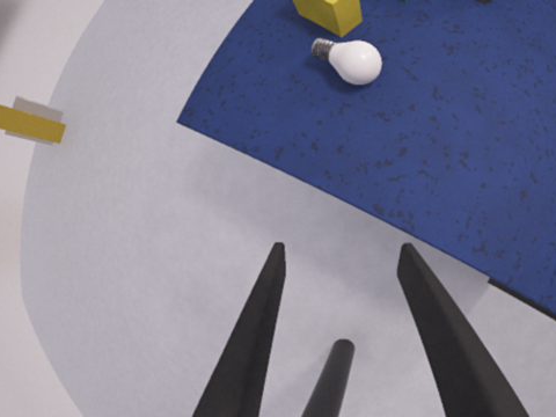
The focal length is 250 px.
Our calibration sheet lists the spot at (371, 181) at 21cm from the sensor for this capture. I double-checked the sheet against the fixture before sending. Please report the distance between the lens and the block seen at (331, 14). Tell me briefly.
That's 19.7cm.
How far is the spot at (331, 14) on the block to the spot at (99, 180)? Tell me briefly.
156.4cm
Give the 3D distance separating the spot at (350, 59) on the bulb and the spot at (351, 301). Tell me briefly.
68.3cm
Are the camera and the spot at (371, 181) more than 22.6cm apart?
no
